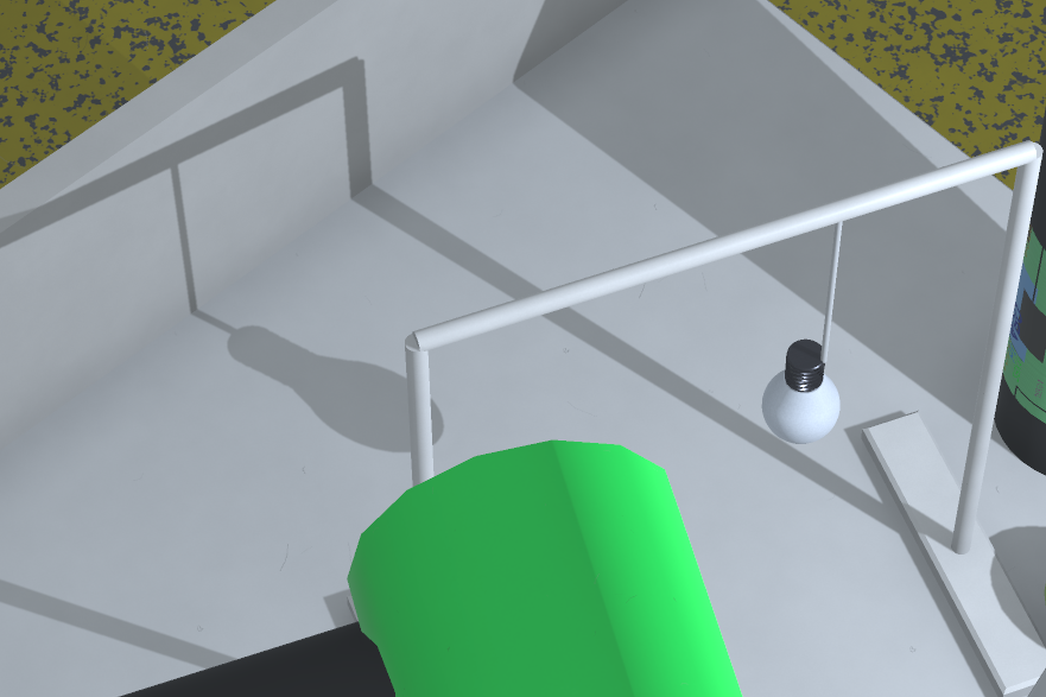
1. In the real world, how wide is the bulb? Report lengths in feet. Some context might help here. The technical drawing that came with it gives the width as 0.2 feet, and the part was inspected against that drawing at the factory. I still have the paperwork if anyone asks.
0.2 feet
